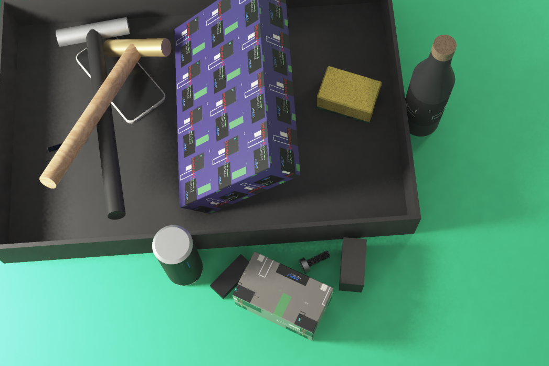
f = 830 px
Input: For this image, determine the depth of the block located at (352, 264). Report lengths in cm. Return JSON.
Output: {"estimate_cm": 115.8}
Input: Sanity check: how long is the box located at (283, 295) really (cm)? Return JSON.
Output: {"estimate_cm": 12.2}
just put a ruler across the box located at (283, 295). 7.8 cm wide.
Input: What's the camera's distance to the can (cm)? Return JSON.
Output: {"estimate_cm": 107.3}
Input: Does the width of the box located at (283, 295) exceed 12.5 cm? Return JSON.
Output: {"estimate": false}
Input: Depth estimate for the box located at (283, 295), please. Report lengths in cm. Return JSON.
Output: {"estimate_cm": 112.1}
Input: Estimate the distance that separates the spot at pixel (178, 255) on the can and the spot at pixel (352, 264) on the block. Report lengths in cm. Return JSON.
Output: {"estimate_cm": 24.8}
